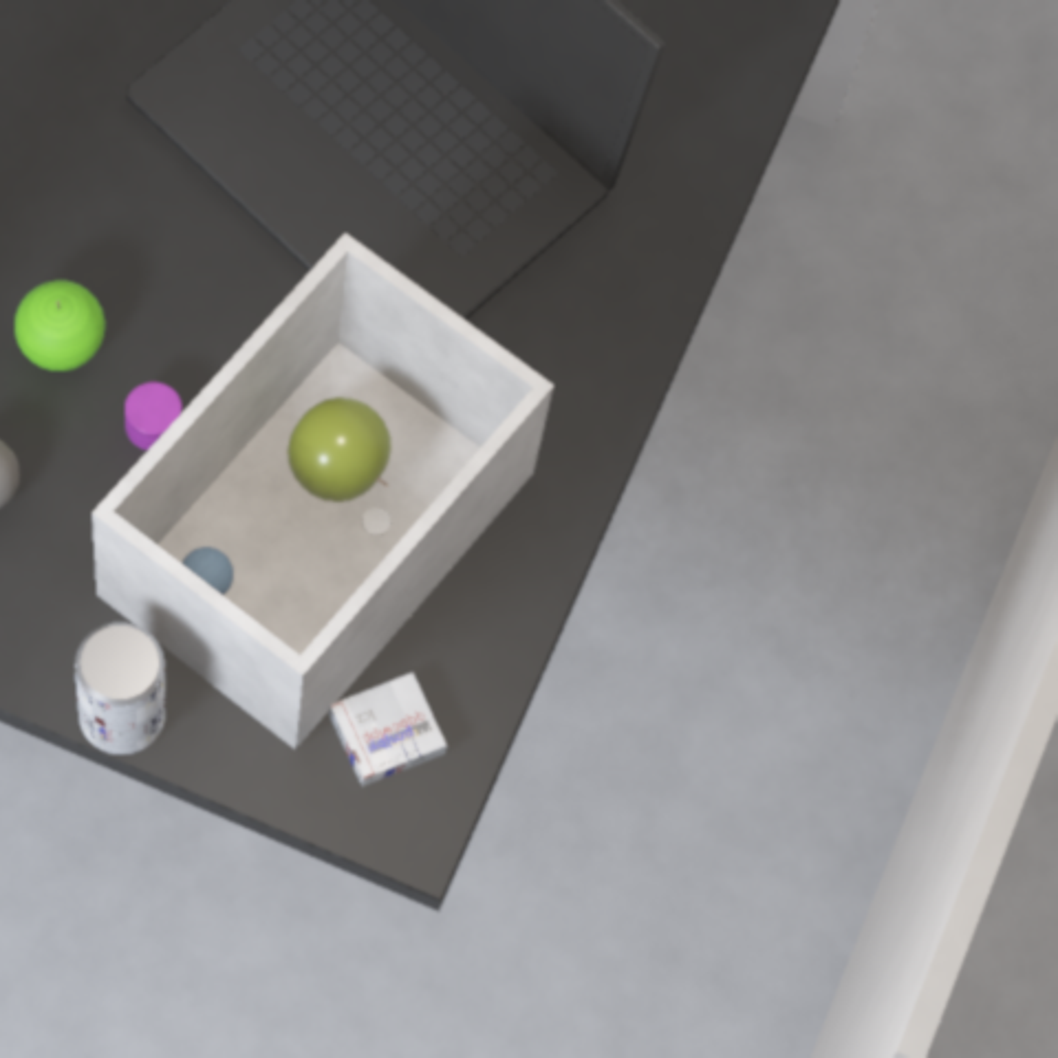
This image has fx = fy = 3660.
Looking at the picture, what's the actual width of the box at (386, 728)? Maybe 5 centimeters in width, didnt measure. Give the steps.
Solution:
Depth ≈ 281.0 cm
Edges: (346, 746), (429, 711)
Size in the image = √((429 - 346)² + (746 - 711)²) = 90 px
Real size = depth · size in the image / focal length = 281.0 · 90 / 3660 = 6.9 cm
